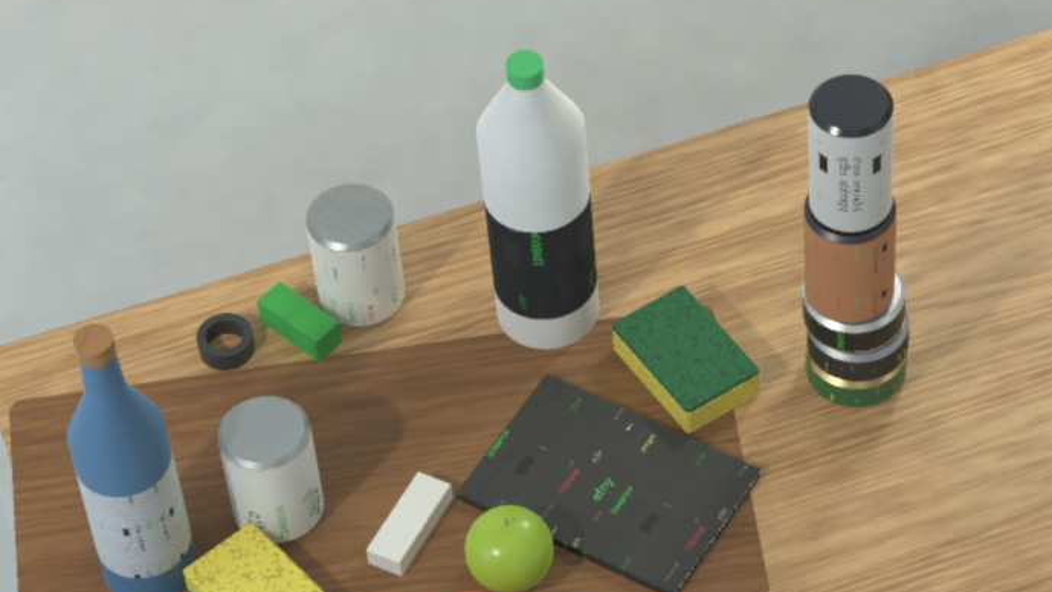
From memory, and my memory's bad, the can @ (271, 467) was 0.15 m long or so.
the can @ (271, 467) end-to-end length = 0.12 m.
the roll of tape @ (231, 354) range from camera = 3.16 m.
